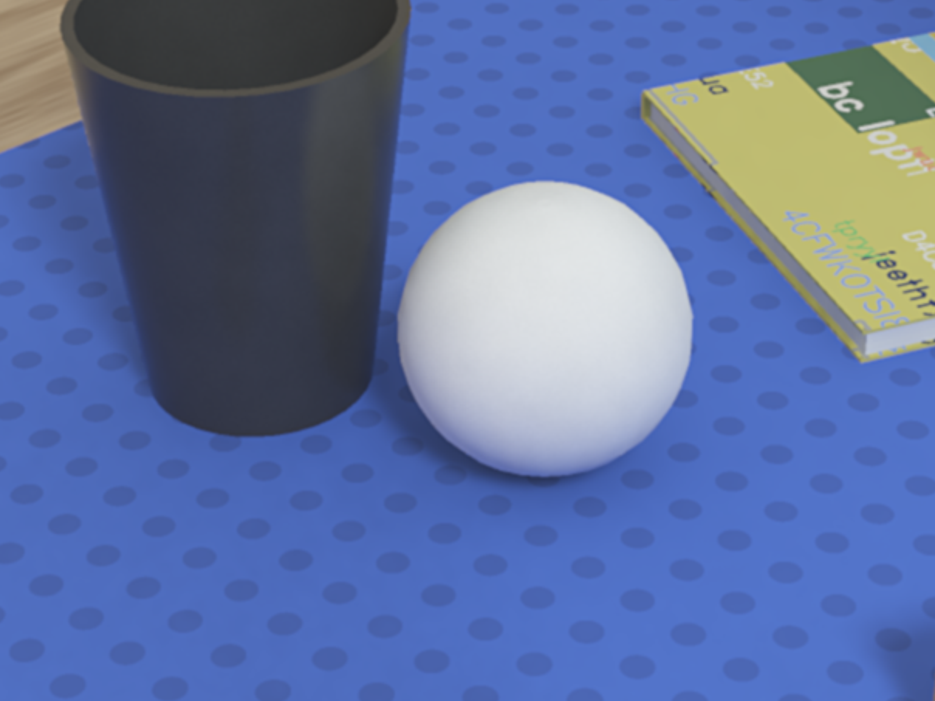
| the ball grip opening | 6.5 cm. |
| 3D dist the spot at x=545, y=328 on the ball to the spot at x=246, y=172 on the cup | 7.3 cm. |
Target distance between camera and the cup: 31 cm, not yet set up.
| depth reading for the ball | 55.7 cm. |
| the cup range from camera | 56.4 cm. |
